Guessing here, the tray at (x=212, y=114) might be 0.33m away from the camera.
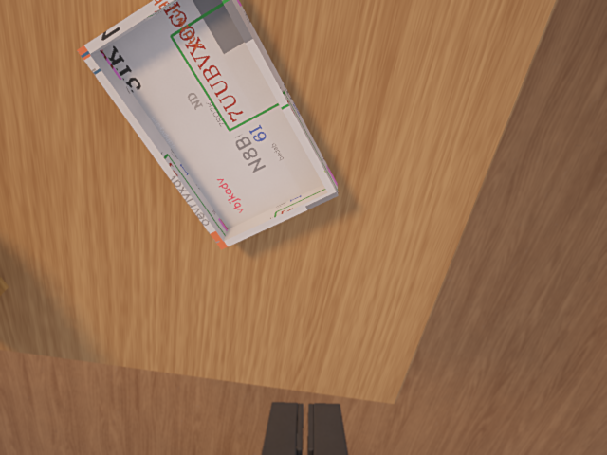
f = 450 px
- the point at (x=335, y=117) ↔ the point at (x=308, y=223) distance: 0.067m
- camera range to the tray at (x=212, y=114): 0.241m
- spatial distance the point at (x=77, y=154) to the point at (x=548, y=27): 0.972m
